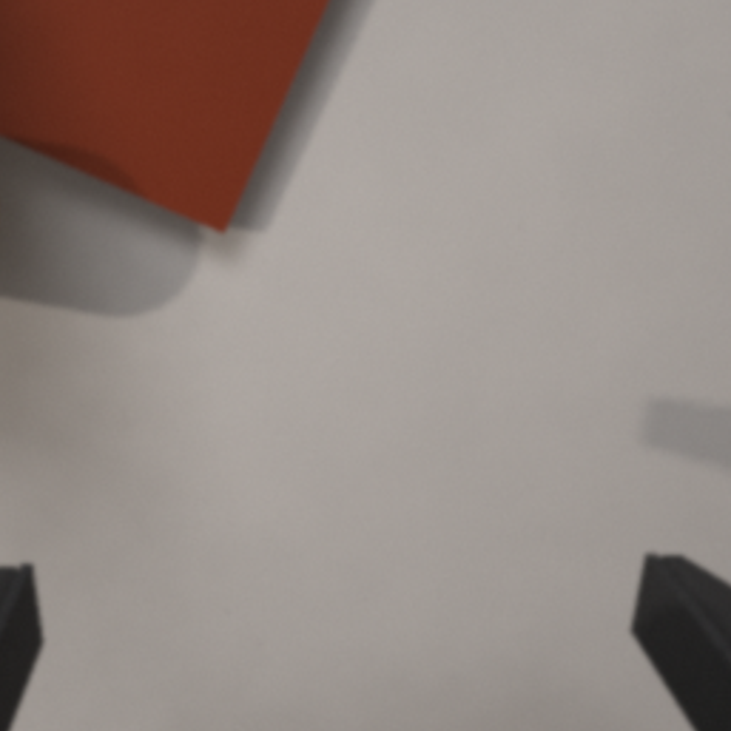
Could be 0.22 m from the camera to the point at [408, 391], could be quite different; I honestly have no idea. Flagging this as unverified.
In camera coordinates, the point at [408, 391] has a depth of 0.217 m.
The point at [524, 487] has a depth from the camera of 0.237 m.
